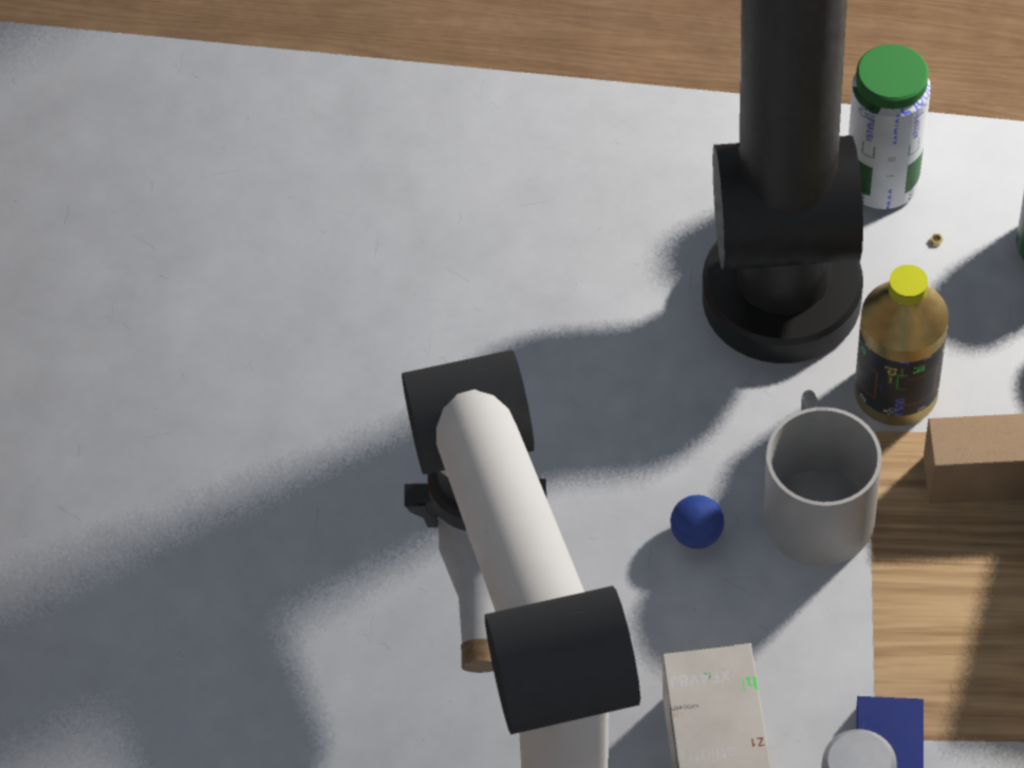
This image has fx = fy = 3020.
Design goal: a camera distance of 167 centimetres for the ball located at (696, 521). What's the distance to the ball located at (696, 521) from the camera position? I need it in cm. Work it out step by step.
Real span ~ 4.1 cm
Endpoints: (670, 521), (723, 521)
Apparent span = 723 - 670 = 53 px
Depth = focal length * real span / apparent span = 3020 * 4.1 / 53 = 233.6 cm
